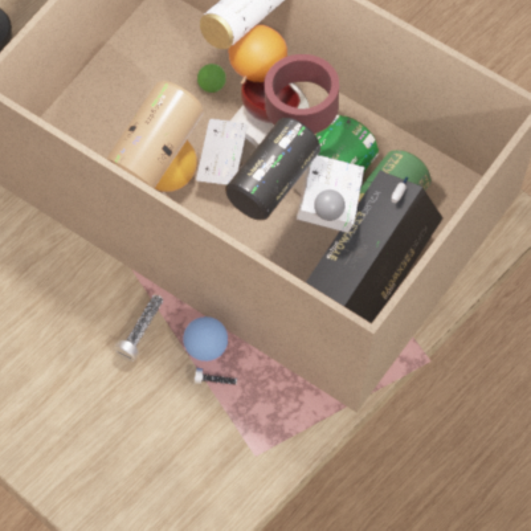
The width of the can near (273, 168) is 6cm.
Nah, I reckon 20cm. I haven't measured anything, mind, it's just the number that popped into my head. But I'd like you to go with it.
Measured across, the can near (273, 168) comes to 6cm.
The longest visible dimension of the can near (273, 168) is 13cm.
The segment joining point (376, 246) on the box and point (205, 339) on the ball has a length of 24cm.
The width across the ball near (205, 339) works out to 5cm.
